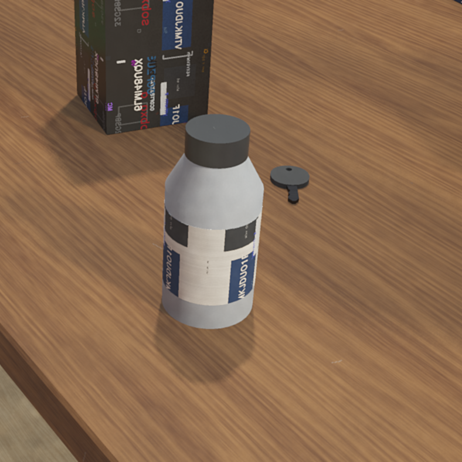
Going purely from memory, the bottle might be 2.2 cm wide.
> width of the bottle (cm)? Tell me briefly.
I'd say 4.5 cm.
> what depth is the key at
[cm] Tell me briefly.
56.6 cm.
